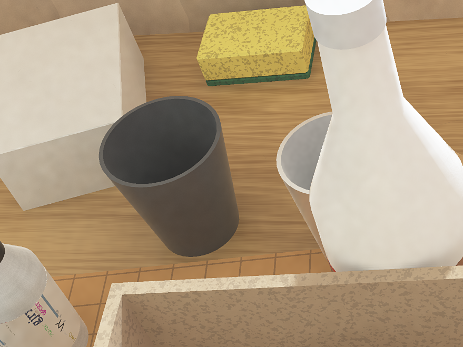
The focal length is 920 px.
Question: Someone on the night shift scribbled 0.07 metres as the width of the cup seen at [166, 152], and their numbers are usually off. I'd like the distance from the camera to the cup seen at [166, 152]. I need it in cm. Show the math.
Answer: Actual size ≈ 7.9 cm
Opposite edges: (137, 210), (223, 138)
Size in pixels = √((223 - 137)² + (210 - 138)²) = 112 px
Distance = focal length × actual size / size in pixels = 920 × 7.9 / 112 = 64.9 cm
